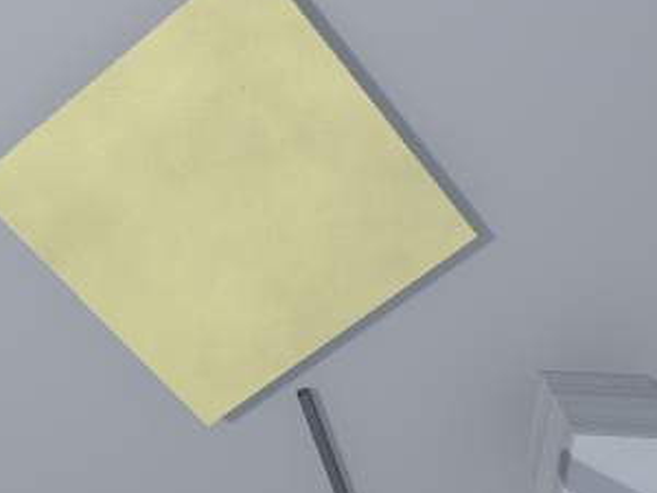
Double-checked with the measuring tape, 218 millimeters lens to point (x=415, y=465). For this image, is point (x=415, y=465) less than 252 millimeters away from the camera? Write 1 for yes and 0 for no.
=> 1
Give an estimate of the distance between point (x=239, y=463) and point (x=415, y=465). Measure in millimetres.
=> 45 millimeters
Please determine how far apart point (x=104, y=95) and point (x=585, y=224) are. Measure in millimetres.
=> 113 millimeters
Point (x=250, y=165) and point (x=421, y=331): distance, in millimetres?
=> 60 millimeters
